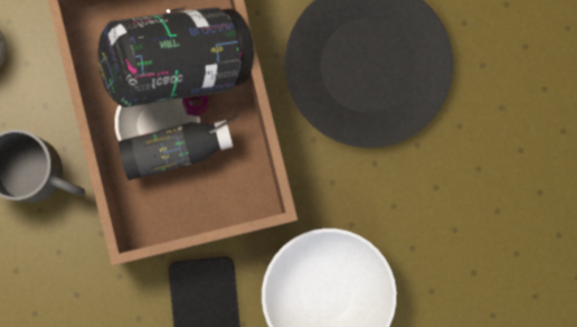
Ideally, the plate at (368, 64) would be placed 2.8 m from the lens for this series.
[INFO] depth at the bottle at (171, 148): 1.61 m
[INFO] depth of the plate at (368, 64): 1.7 m
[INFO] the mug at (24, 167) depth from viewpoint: 1.68 m
